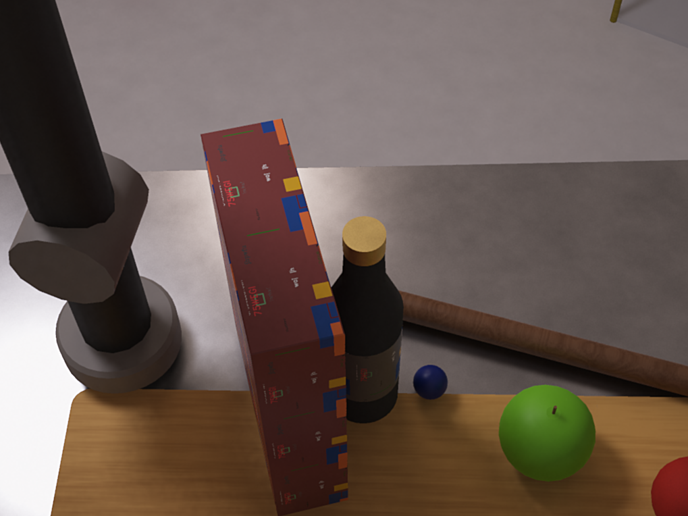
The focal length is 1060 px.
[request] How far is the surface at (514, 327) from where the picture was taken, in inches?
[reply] 36.1
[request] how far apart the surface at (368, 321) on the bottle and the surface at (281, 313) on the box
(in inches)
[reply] 5.3
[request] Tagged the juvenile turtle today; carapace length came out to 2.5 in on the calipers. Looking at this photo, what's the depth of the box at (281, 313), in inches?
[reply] 25.6
